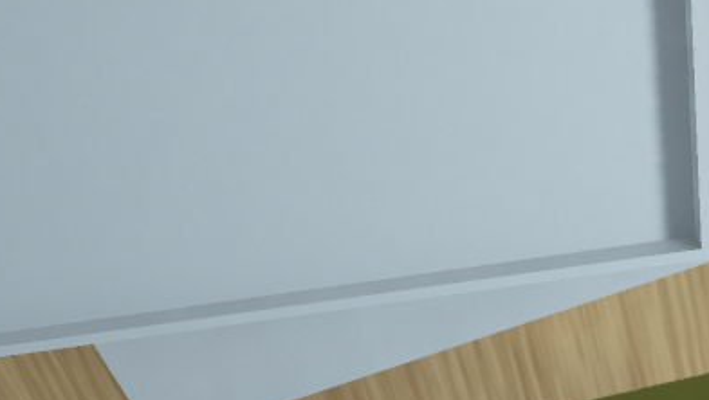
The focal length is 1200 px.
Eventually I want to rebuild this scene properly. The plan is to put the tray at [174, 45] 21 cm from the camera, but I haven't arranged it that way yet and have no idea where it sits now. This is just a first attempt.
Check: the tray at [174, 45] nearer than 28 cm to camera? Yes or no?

No

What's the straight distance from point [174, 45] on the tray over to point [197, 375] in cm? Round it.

12 cm

